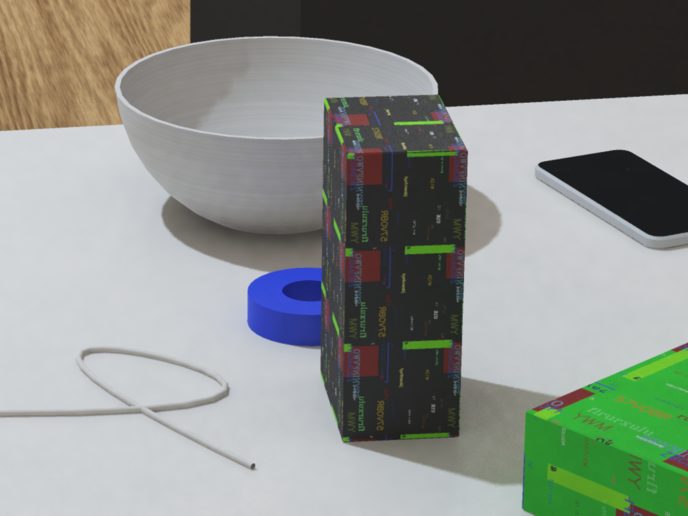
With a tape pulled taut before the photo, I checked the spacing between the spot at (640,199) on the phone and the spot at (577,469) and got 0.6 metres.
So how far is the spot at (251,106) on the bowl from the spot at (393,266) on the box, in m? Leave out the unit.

0.57

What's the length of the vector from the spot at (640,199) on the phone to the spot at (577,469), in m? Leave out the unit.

0.6

